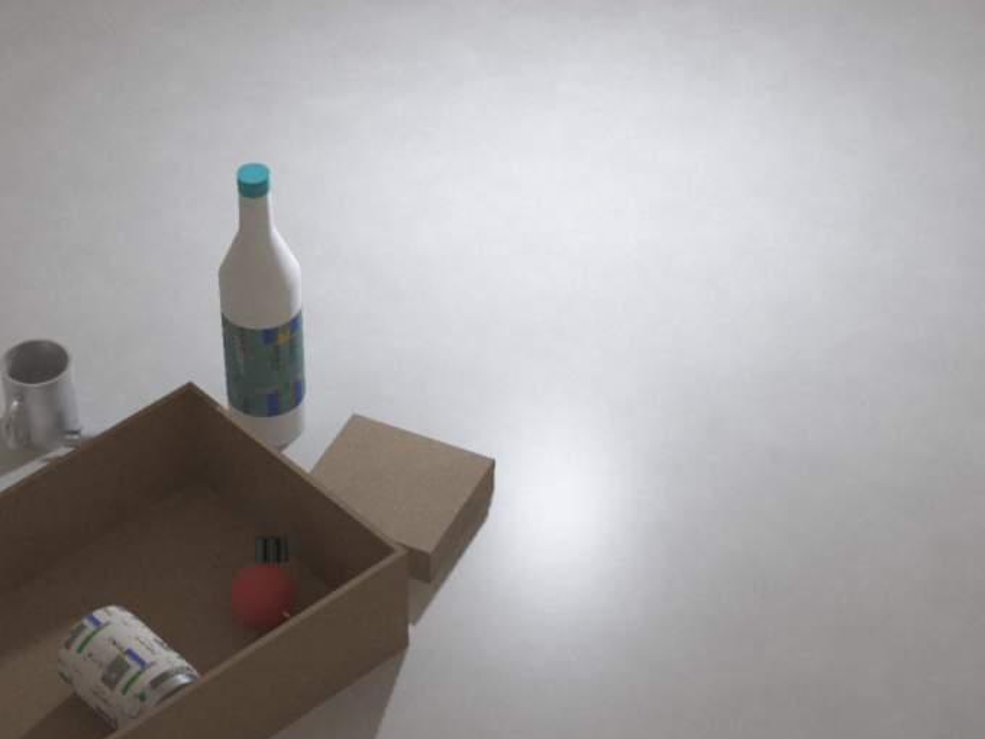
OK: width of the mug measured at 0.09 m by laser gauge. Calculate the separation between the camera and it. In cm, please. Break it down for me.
Physical size = 9.0 cm (your figure)
Opposite edges: (5, 395), (76, 394)
Apparent size = sqrt((76 - 5)^2 + (395 - 394)^2) = 71 px
Focal length ≈ 2740 px
Depth = focal length * physical size / apparent size = 2740 * 9.0 / 71 = 347.3 cm
